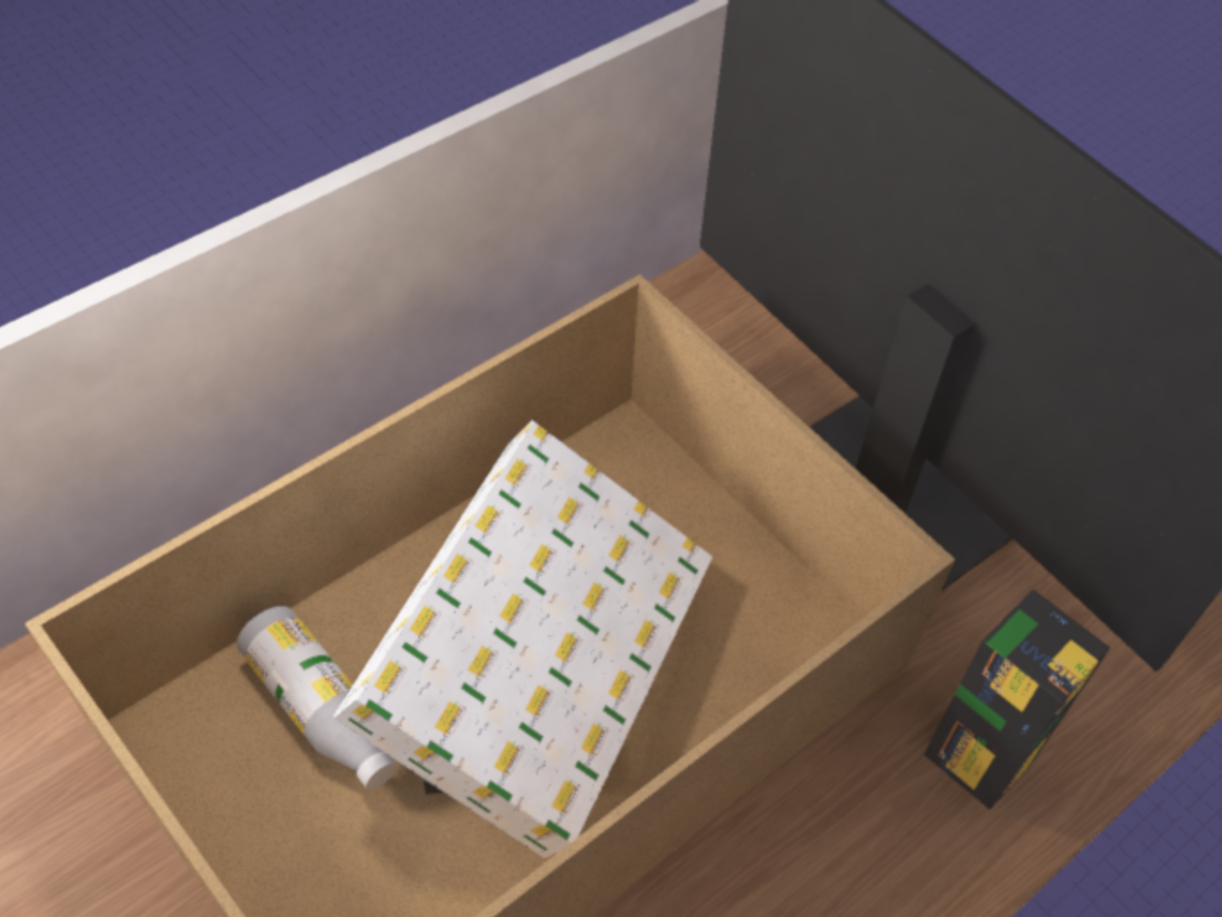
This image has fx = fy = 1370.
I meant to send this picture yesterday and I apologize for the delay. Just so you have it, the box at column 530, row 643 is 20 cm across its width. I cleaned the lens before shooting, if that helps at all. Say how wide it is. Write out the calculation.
Physical size ≈ 20.0 cm (as stated)
No estimate is needed, so the answer is 20.0 cm.
